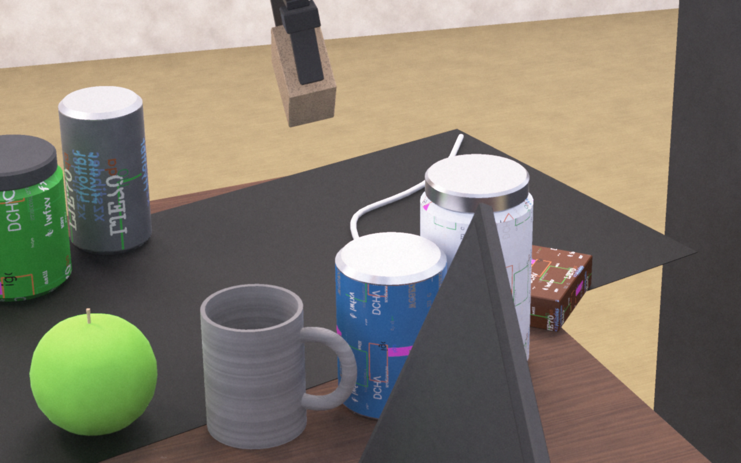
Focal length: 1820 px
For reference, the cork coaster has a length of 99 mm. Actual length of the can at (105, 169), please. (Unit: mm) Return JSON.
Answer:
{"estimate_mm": 134}
